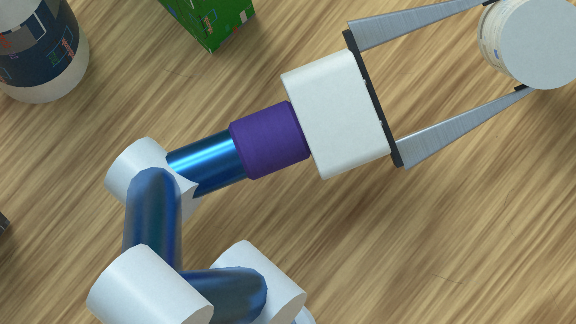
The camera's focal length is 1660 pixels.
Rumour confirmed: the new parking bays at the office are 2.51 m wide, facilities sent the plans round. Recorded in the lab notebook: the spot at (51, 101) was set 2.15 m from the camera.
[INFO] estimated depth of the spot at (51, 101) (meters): 2.15
